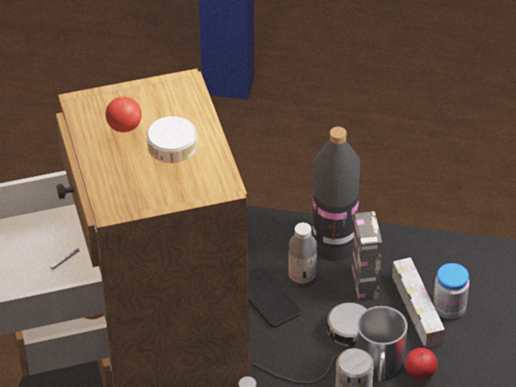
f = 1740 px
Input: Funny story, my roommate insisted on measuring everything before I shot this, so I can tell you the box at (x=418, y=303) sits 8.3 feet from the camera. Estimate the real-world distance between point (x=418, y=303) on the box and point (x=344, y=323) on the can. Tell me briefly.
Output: 0.4 feet
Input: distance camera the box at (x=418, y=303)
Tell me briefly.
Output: It's 8.3 feet, as stated.
